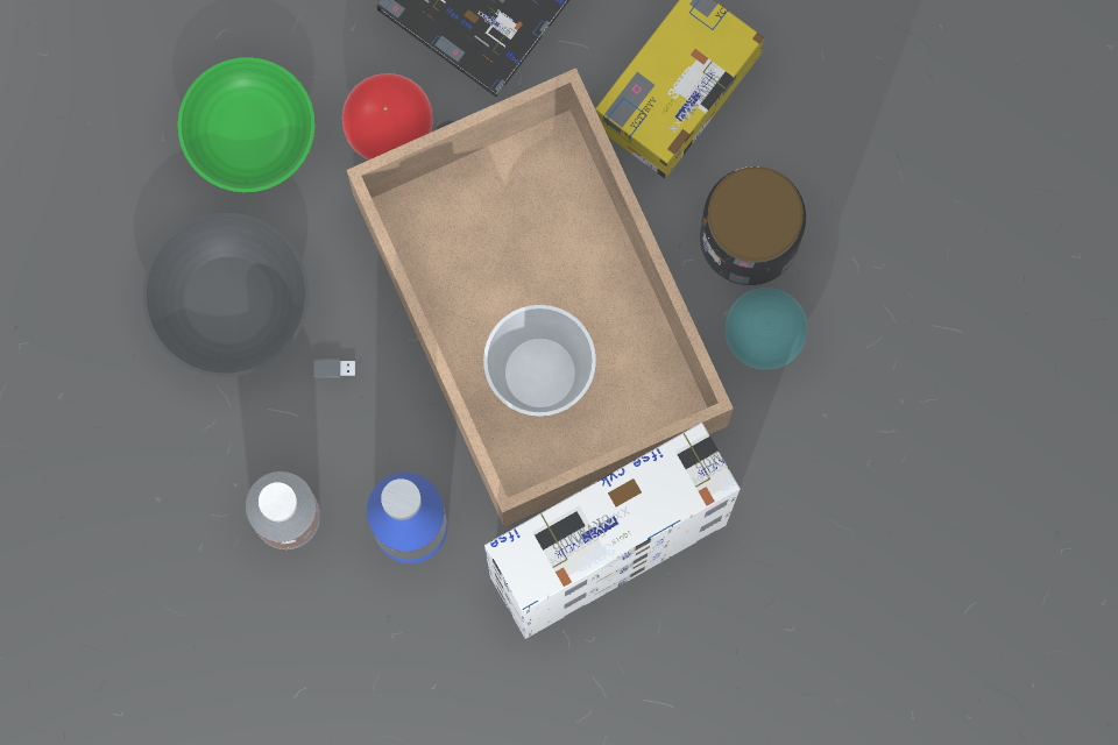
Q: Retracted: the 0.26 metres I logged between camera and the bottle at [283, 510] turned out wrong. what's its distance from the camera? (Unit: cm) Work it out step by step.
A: True size ≈ 5.4 cm
Endpoints: (252, 525), (314, 495)
Size in the image = sqrt((314 - 252)^2 + (525 - 495)^2) = 69 px
Focal length ≈ 4520 px
Depth = focal length * true size / size in the image = 4520 * 5.4 / 69 = 353.7 cm
